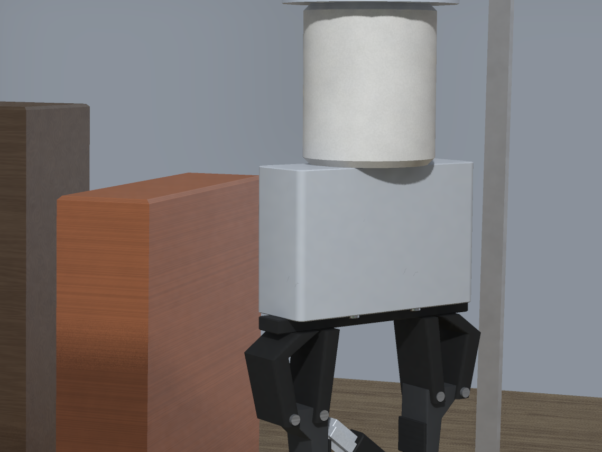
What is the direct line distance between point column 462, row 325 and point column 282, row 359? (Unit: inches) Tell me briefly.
As the crow flies, point column 462, row 325 to point column 282, row 359 is 3.9 inches.
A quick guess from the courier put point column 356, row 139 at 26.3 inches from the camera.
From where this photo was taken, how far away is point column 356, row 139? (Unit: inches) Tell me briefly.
The distance between the lens and point column 356, row 139 is 26.1 inches.
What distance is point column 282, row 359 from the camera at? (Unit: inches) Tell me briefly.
The depth of point column 282, row 359 is 26 inches.
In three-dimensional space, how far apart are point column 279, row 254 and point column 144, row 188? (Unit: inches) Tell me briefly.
Measured point to point, point column 279, row 254 and point column 144, row 188 are 40.6 inches apart.
